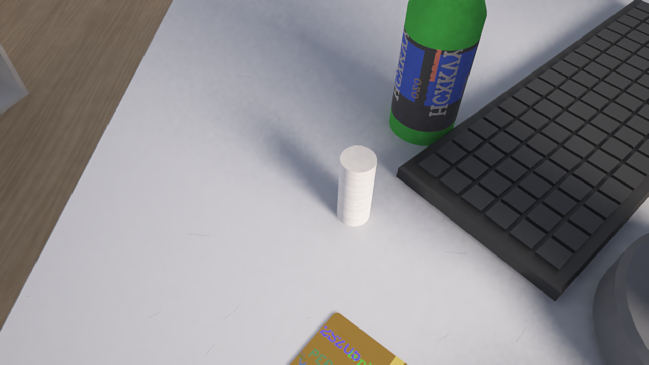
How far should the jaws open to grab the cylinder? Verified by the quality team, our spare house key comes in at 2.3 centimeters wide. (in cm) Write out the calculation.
Distance ≈ 30.0 cm
Edges: (338, 183), (373, 188)
Span in the image = √((373 - 338)² + (188 - 183)²) = 35 px
Focal length ≈ 490 px
Actual span = distance · span in the image / focal length = 30.0 · 35 / 490 = 2.1 cm
